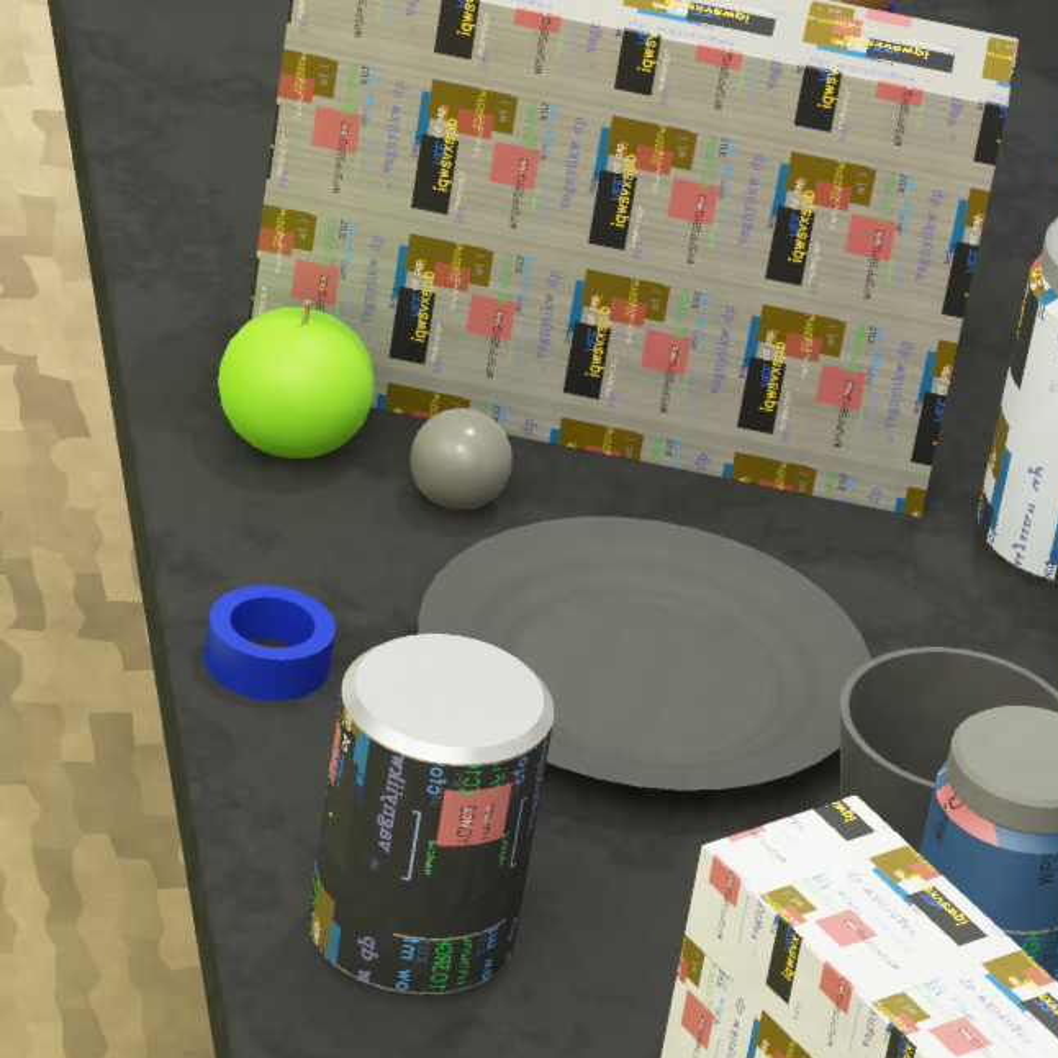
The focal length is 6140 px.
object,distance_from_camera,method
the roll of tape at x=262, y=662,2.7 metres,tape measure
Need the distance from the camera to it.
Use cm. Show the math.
Distance from the camera = 270.0 cm (your figure)
So the depth is 270.0 cm.
